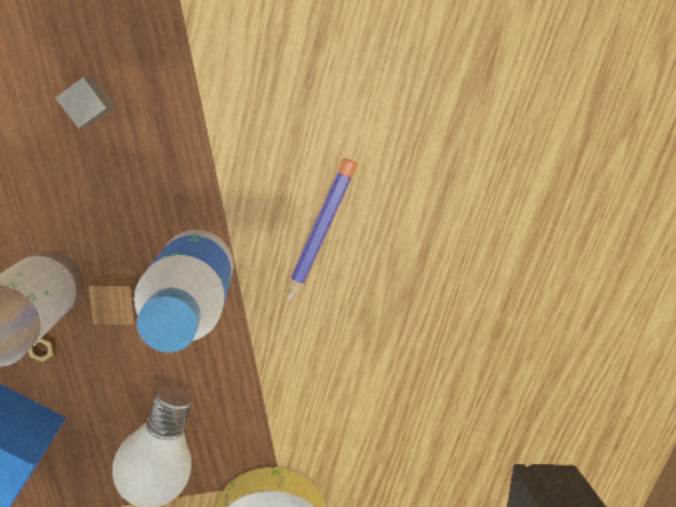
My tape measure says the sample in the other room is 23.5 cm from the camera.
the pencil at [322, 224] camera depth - 36.5 cm.
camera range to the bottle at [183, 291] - 28.3 cm.
